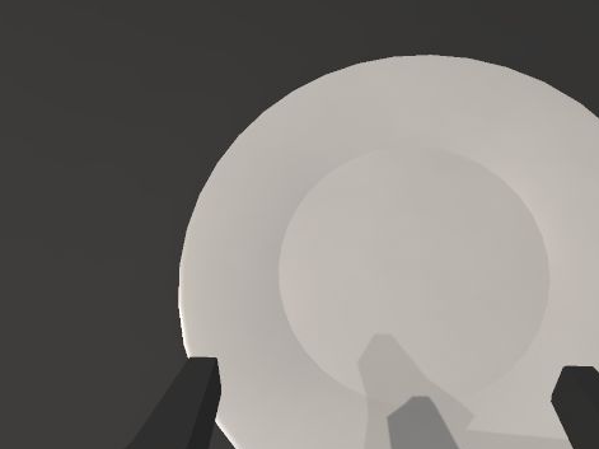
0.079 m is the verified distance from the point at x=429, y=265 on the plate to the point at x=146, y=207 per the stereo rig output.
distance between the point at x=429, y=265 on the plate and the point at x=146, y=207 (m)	0.079
